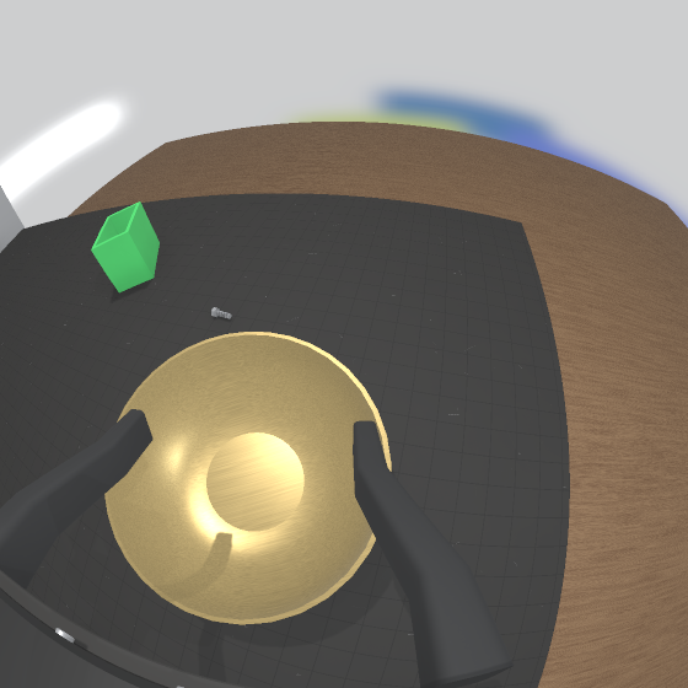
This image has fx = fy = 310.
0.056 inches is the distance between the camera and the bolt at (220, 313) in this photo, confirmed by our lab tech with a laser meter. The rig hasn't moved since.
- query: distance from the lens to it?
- 0.056 inches can't be right. It looks like about 12.1 inches.
